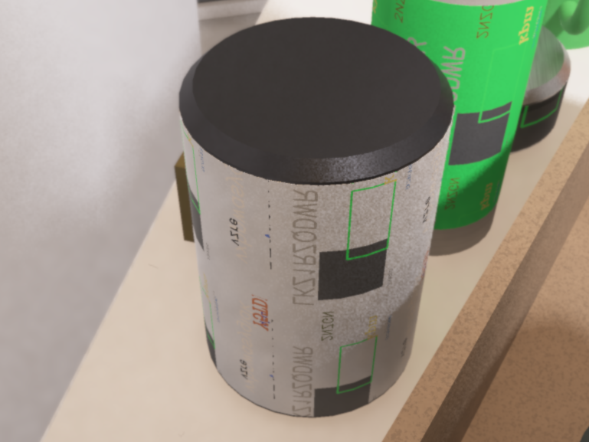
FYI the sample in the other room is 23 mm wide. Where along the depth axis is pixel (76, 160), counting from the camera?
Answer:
I'd say 712 mm.
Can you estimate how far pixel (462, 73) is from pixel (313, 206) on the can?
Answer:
roughly 92 mm
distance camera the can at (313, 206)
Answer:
Approximately 193 mm.
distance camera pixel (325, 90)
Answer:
Approximately 208 mm.
